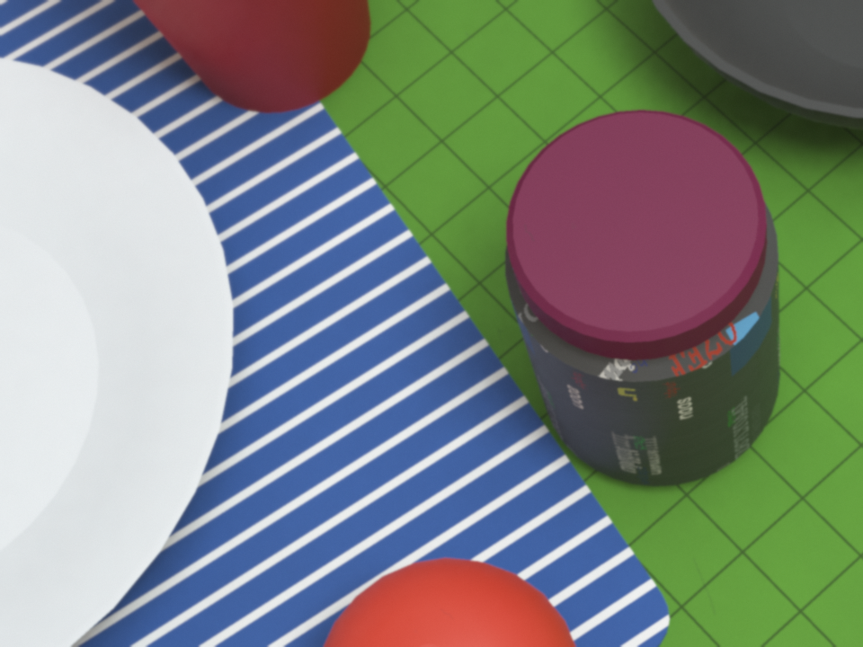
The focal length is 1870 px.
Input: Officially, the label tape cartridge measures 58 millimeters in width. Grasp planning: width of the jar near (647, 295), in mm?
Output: Somewhere near 68 millimeters.
